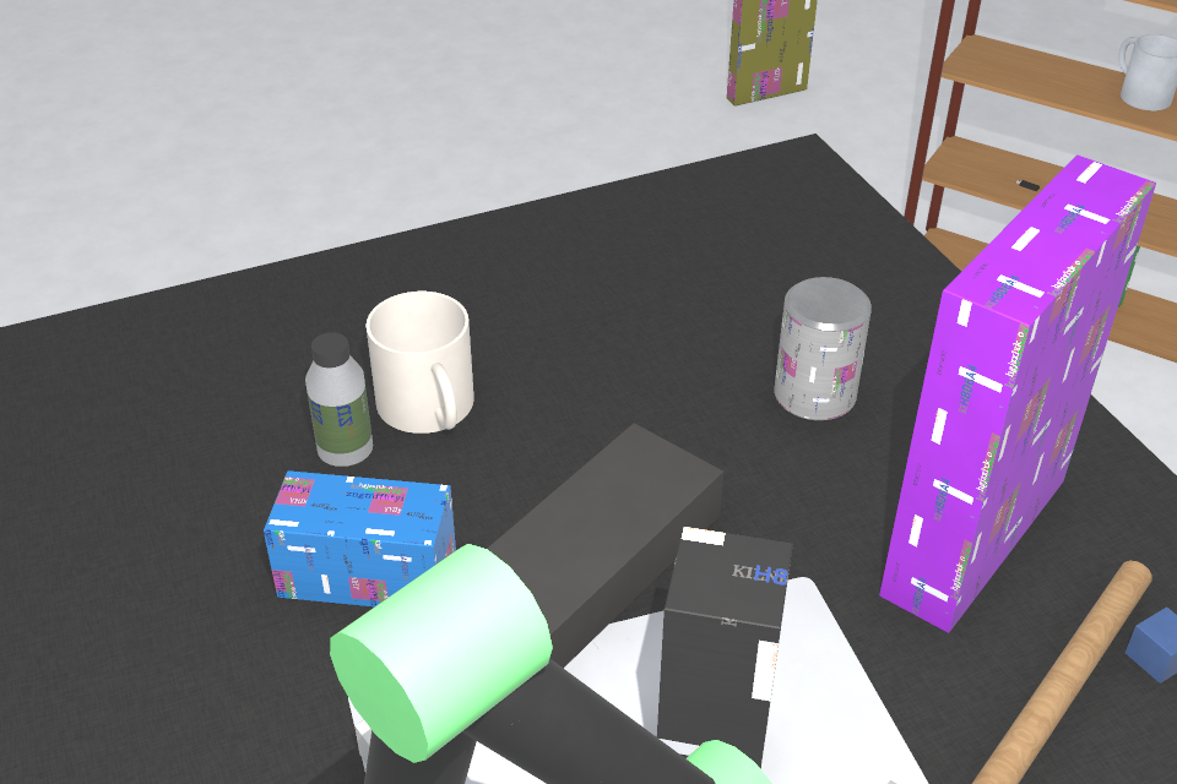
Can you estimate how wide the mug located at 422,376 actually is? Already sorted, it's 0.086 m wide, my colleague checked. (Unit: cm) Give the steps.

Real size ~ 8.6 cm (from the question)
No estimate is needed, so the answer is 8.6 cm.
